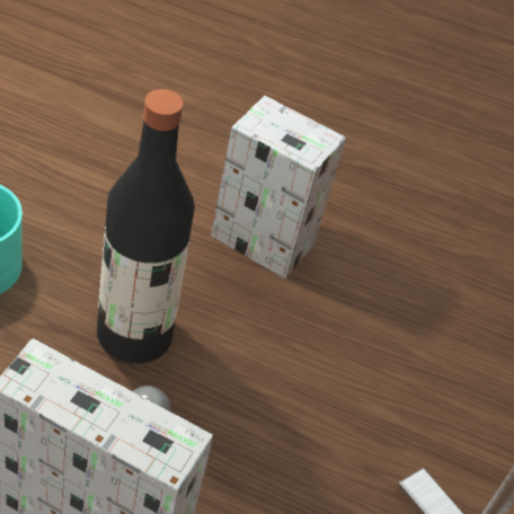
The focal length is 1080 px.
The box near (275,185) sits 1060 mm from the camera.
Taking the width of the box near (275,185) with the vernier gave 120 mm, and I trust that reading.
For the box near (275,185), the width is 120 mm.
